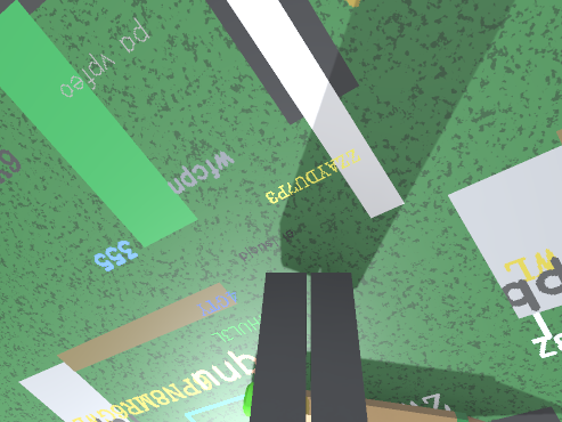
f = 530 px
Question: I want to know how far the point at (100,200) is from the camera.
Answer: 14.2 centimeters or so.

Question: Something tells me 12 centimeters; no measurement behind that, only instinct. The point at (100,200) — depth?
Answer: Roughly 14.2 centimeters from the viewpoint.

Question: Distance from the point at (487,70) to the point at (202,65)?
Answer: The distance is about 6 centimeters.

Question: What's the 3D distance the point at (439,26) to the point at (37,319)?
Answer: The distance is about 14.8 centimeters.

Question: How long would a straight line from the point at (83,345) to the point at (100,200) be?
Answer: 6 centimeters

